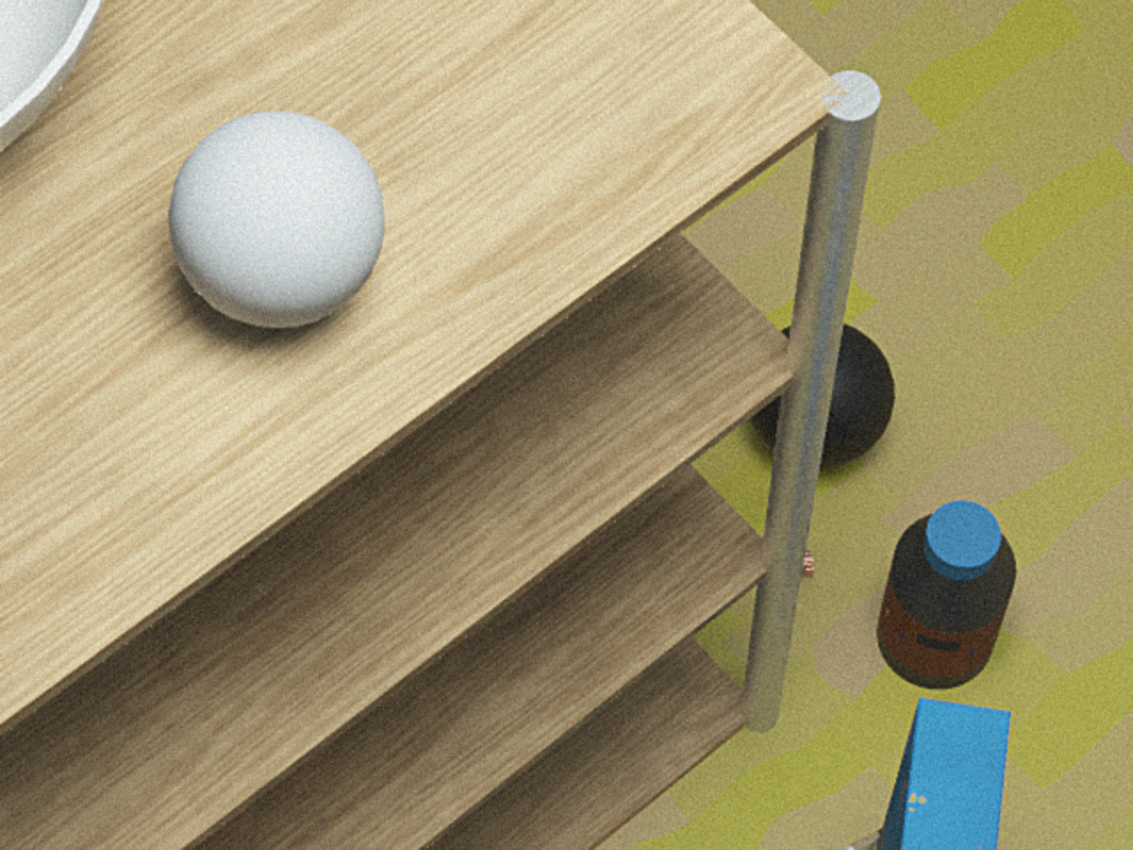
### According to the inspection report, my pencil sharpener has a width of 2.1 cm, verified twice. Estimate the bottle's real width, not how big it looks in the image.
5 cm

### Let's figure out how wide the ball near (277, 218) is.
5.5 cm

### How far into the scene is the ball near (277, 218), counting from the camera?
70.1 cm

